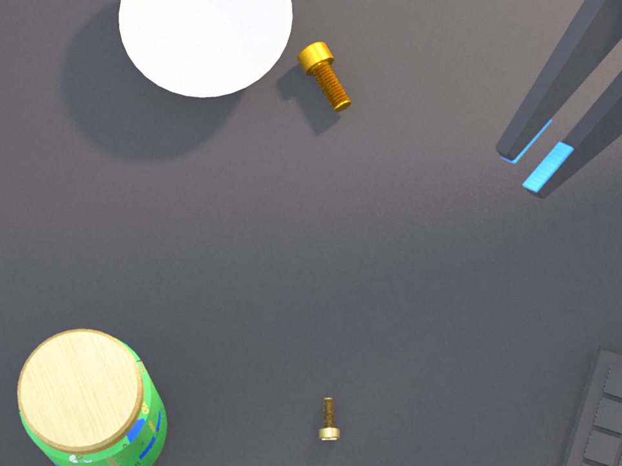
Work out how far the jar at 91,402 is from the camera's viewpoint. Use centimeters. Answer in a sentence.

It's roughly 94.3 cm from the lens.

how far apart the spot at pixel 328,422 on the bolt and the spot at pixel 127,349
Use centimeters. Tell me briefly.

About 14.2 cm, straight-line.

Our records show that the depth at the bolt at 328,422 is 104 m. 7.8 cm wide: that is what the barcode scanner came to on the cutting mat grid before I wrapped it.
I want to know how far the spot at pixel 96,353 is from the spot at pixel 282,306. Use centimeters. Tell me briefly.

Around 15.1 cm.

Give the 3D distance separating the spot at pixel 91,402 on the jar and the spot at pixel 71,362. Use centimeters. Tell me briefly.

2.3 cm

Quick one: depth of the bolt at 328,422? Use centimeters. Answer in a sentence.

Roughly 104 cm. The 104 m figure must have the wrong number or unit.

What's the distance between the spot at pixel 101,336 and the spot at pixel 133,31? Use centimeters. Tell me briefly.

22.1 cm or so.

